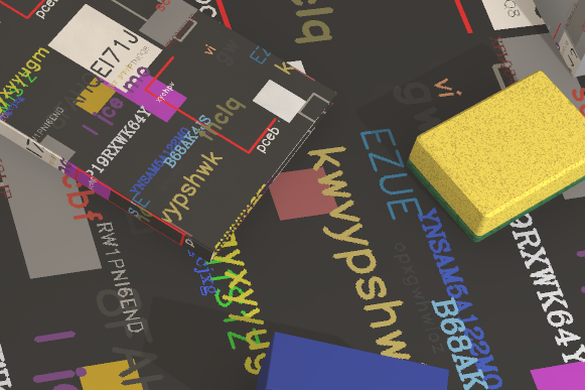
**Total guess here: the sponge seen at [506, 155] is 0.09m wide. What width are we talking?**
0.08m

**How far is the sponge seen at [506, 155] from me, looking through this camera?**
1.61m

